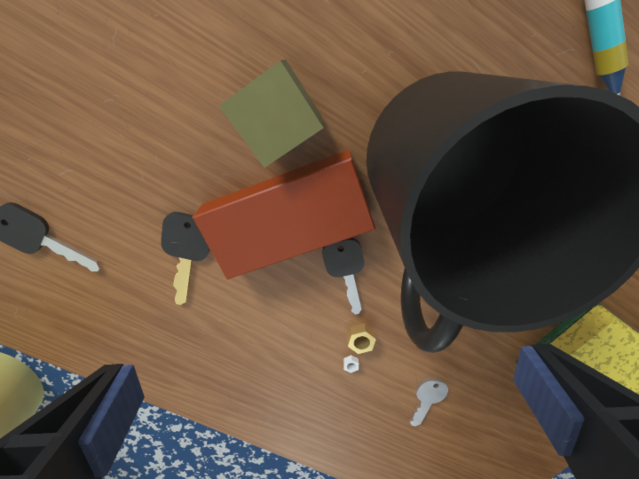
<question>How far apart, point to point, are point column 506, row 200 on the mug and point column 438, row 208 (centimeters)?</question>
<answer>3.4 centimetres</answer>
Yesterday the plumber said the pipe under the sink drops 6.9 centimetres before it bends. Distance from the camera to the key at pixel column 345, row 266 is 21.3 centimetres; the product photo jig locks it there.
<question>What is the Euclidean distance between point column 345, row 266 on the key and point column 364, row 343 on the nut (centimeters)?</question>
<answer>5.5 centimetres</answer>
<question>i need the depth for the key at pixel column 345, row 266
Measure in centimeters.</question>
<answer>21.3 centimetres</answer>
